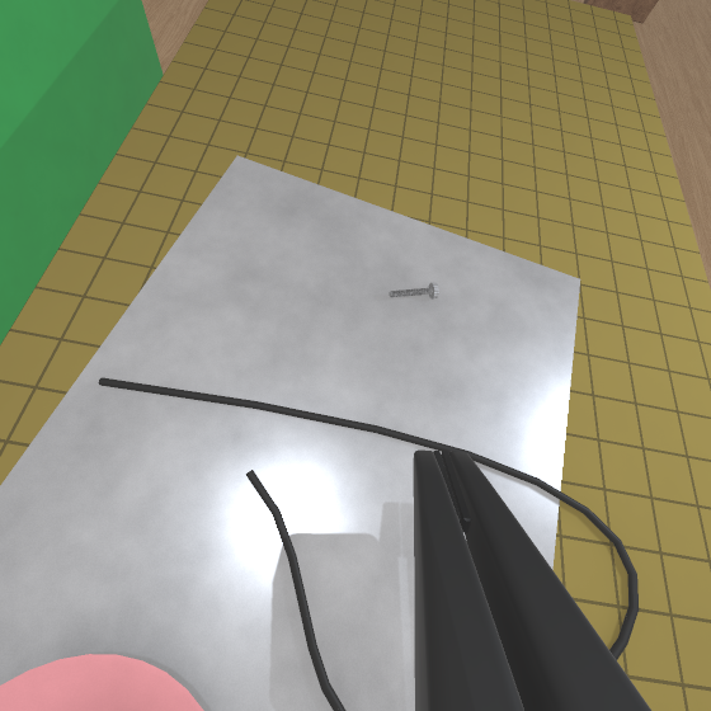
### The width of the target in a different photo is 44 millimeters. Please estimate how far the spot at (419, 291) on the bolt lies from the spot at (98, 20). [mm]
about 742 millimeters

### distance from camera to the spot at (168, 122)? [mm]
about 406 millimeters

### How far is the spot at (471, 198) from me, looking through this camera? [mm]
about 420 millimeters

